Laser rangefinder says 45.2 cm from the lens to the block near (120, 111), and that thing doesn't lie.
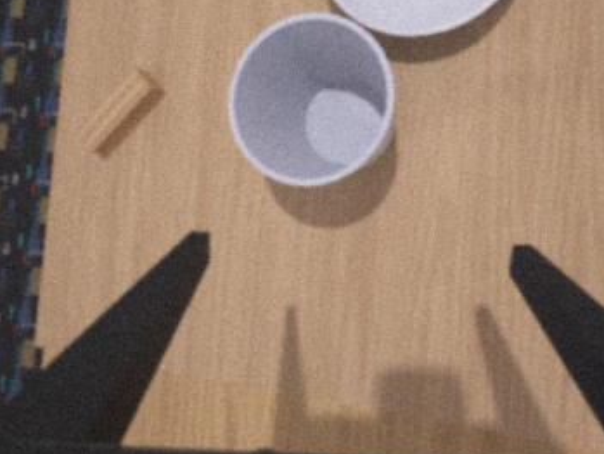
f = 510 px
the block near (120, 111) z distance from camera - 45.2 cm
